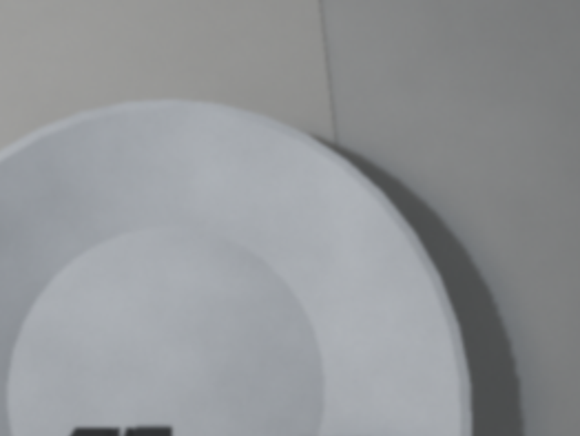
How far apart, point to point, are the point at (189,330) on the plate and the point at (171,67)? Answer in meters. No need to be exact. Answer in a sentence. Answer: A straight line from the point at (189,330) on the plate to the point at (171,67) would be 0.1 m long.
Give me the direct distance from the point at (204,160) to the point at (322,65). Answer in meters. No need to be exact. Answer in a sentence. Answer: From the point at (204,160) to the point at (322,65) it is 0.06 m.
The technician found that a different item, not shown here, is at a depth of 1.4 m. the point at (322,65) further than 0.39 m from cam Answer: No.
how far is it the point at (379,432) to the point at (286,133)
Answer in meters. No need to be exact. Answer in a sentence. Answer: Measured in 3D, the distance from the point at (379,432) to the point at (286,133) is 0.09 m.
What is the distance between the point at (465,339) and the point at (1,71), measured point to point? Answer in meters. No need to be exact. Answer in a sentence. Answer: Measured point to point, the point at (465,339) and the point at (1,71) are 0.18 m apart.
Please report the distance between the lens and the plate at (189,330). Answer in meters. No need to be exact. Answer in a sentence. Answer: The plate at (189,330) is at a depth of 0.22 m.
